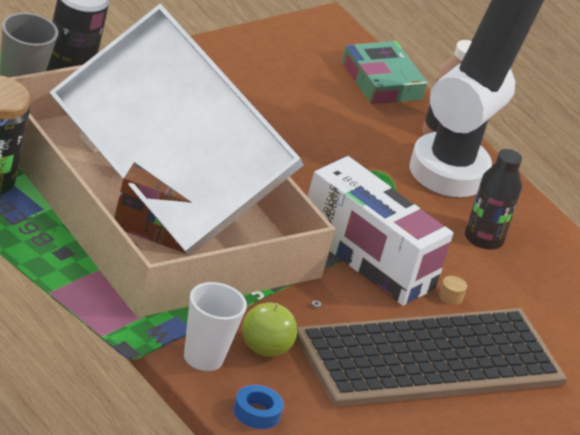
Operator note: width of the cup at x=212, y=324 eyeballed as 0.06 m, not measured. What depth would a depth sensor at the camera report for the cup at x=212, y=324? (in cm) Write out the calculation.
Physical size ≈ 5.7 cm
Endpoints: (187, 324), (237, 329)
Apparent size = √((237 − 187)² + (329 − 324)²) = 50 px
Focal length ≈ 3220 px
Distance from the camera = focal length × physical size ÷ apparent size = 3220 × 5.7 ÷ 50 = 367.1 cm
